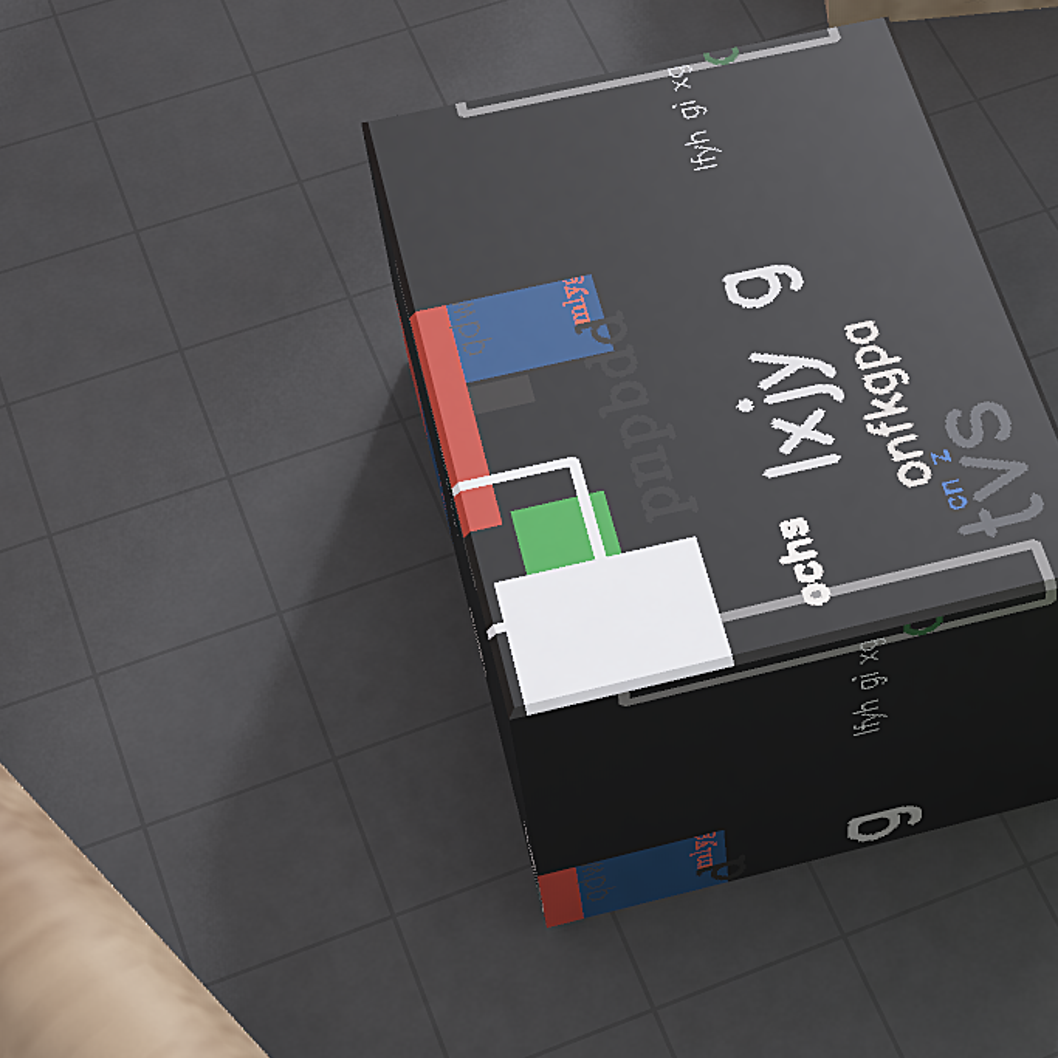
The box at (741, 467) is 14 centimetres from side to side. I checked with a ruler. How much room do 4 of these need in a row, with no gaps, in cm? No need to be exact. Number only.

56

